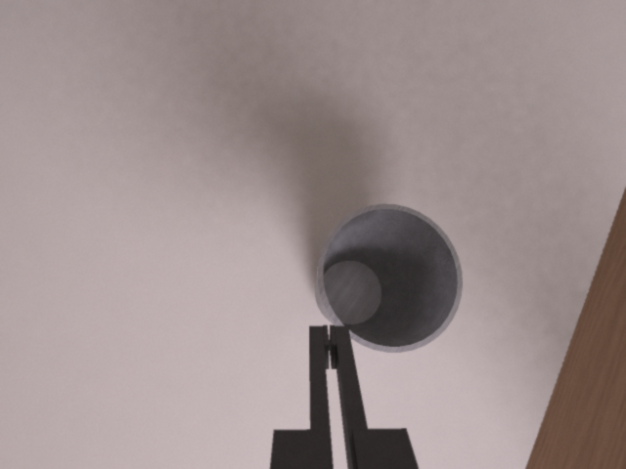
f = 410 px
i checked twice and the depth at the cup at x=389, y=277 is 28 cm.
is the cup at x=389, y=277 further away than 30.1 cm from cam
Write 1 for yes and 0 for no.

0

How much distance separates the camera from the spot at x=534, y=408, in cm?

It's 29.4 cm away.

